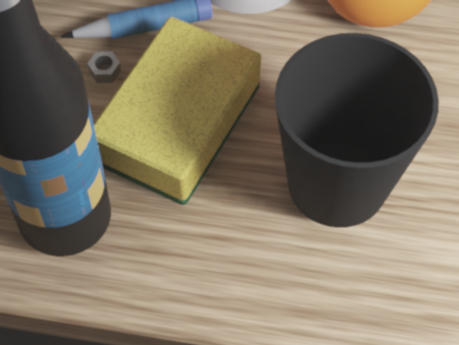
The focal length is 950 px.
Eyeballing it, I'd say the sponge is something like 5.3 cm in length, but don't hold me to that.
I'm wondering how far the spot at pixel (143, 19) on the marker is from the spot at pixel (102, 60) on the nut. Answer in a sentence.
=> From the spot at pixel (102, 60) on the nut to the spot at pixel (143, 19) on the marker it is 4 cm.
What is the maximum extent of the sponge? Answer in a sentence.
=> The span of the sponge along its longest direction is 11.2 cm.
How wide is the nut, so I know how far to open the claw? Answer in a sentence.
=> The physical width of the nut comes out to 2.1 cm.
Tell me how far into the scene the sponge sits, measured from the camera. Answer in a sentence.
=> The distance between the lens and the sponge is 59.6 cm.
